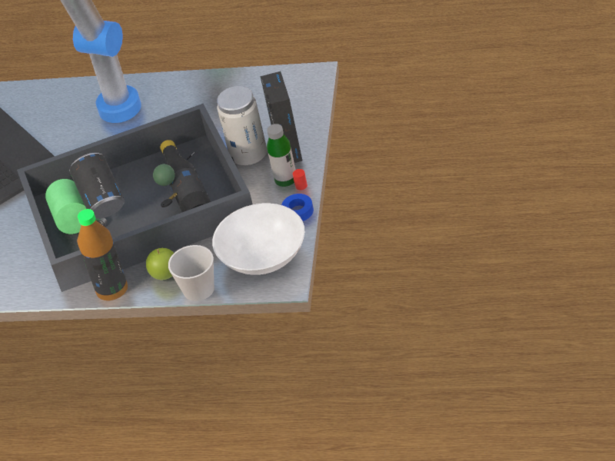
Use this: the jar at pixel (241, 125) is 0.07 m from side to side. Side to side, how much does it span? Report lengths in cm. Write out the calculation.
Physical size ≈ 7.0 cm (from the question)
No estimate is needed, so the answer is 7.0 cm.
